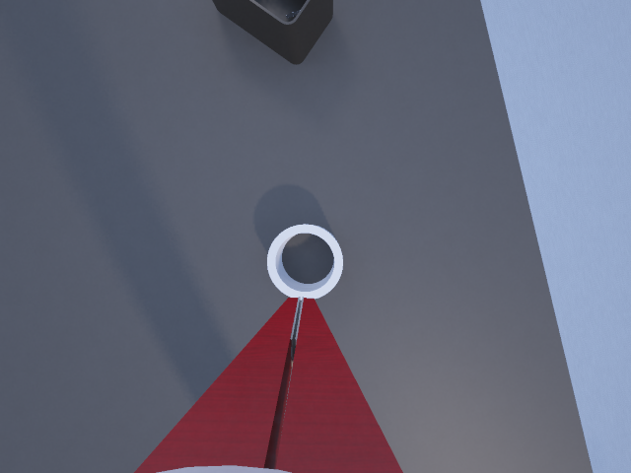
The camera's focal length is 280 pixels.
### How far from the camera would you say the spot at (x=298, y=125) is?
about 399 millimetres

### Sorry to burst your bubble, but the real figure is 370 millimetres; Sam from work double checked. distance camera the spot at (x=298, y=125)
370 millimetres

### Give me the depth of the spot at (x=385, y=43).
about 360 millimetres

